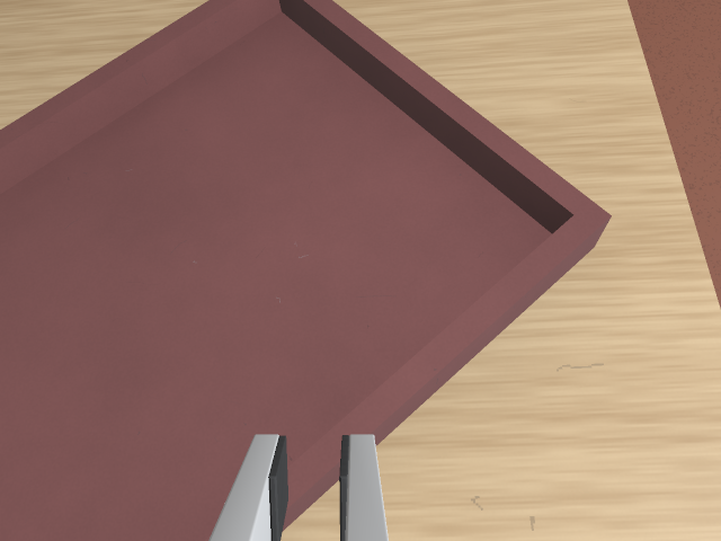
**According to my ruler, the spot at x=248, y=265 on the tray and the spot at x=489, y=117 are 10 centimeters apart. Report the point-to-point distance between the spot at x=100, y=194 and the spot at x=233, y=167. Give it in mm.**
47

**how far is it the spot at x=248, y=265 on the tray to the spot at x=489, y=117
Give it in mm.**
100

